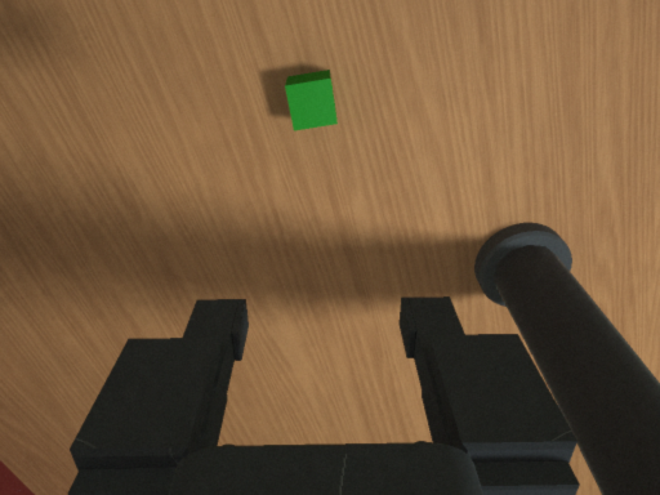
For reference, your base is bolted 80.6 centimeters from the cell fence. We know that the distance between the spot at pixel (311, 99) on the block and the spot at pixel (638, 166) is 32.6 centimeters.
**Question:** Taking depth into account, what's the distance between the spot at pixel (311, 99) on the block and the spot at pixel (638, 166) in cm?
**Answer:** 32.6 centimeters.

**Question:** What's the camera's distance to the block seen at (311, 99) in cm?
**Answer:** About 38.8 centimeters.

